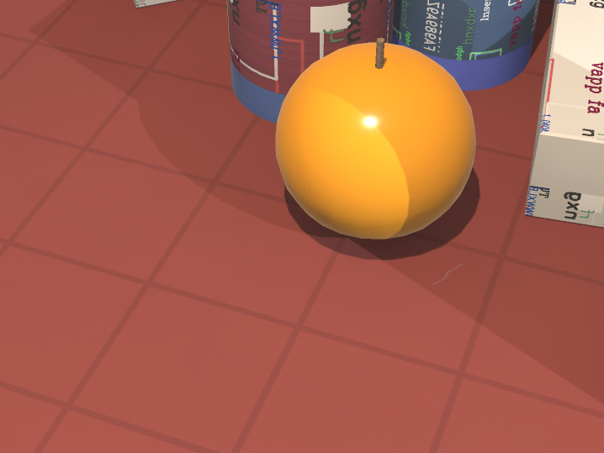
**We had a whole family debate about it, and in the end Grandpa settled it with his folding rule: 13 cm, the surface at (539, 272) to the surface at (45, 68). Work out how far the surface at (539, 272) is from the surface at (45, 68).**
It comes to 13 cm.

